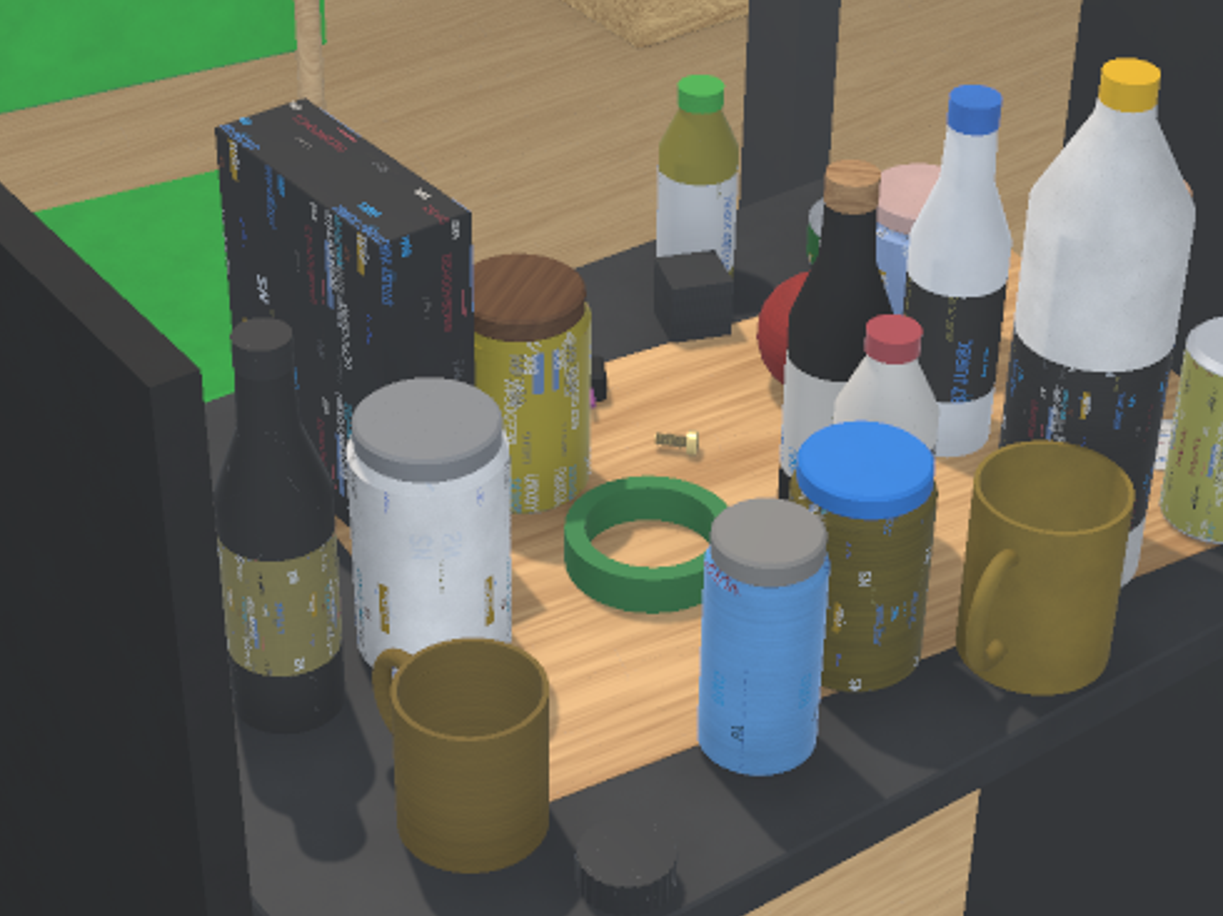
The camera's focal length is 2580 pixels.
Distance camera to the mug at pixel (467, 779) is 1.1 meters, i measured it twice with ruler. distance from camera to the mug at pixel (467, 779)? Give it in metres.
1.1 meters

